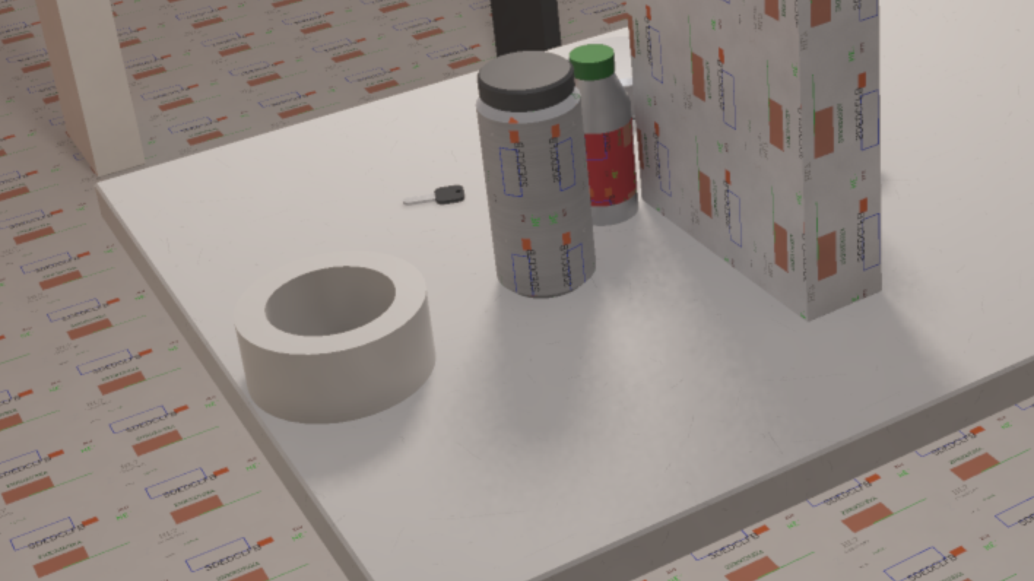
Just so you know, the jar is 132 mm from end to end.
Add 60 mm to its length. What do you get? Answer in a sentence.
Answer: That would be 192 mm.
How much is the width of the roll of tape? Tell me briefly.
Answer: 90 mm
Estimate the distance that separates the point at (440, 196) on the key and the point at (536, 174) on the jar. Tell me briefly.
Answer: Straight line: 159 mm.
